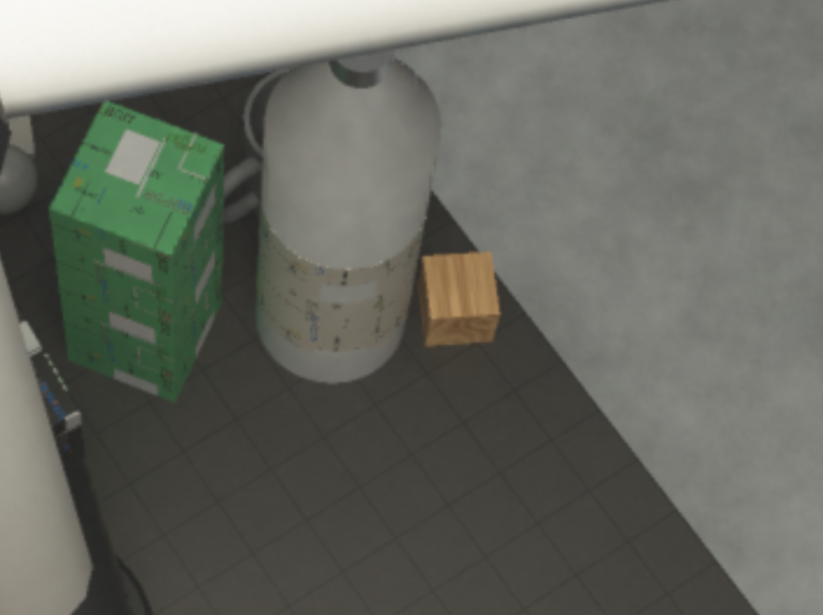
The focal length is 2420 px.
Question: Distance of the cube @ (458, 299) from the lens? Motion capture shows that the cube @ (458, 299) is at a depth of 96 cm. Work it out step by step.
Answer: Distance from the camera ≈ 96.0 cm (from the question)
So the depth is 96.0 cm.
